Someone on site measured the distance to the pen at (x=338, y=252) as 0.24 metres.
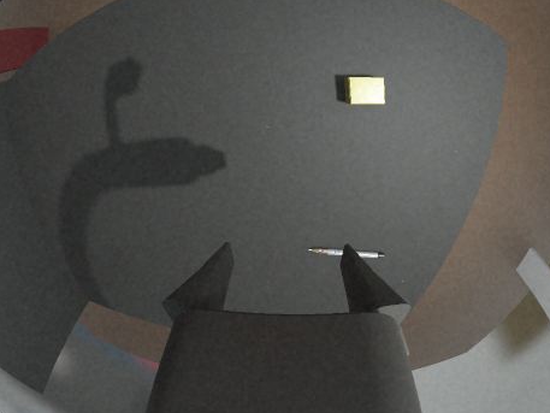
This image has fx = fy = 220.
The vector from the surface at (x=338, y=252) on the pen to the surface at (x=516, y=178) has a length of 1.38 metres.
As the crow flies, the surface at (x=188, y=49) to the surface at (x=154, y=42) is 0.04 metres.
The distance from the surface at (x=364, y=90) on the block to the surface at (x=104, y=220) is 0.35 metres.
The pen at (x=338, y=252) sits 0.24 metres from the camera.
